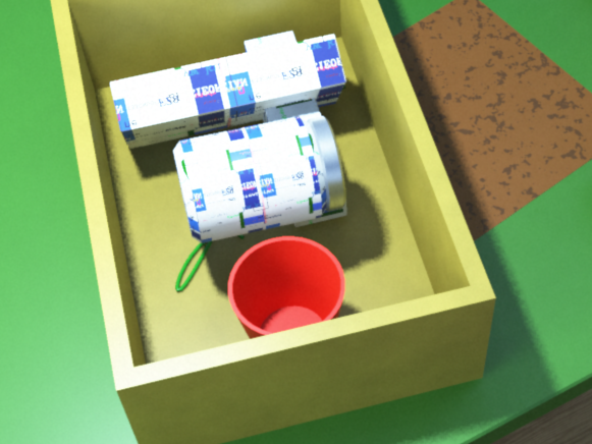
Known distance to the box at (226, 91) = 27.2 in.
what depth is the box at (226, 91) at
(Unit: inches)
27.2
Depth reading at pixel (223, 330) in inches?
26.3
